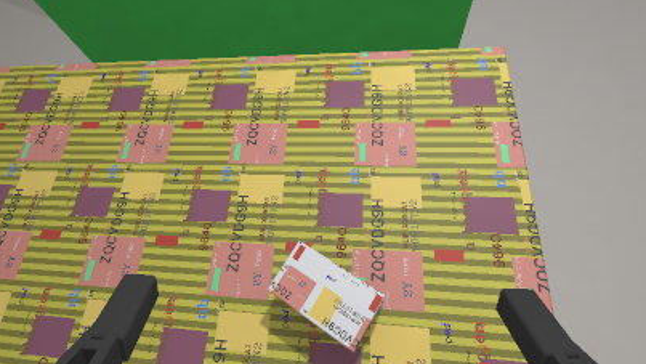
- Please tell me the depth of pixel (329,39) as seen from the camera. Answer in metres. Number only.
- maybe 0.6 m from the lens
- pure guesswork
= 0.774
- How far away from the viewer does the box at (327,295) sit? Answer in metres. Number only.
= 0.359
